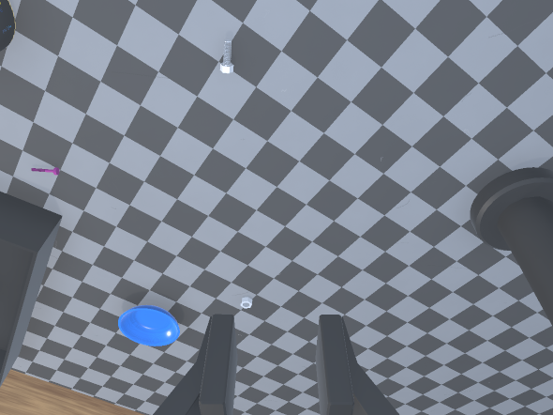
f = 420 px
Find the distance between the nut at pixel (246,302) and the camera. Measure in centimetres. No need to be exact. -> 53 cm
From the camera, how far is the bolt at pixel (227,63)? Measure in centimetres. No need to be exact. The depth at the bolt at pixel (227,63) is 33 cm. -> 33 cm
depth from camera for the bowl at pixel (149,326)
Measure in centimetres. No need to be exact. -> 54 cm
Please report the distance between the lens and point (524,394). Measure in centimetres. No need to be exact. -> 62 cm
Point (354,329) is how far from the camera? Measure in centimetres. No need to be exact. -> 54 cm
